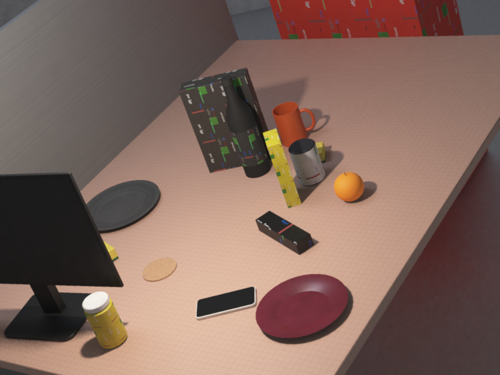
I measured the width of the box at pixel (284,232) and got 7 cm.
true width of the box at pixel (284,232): 7 cm
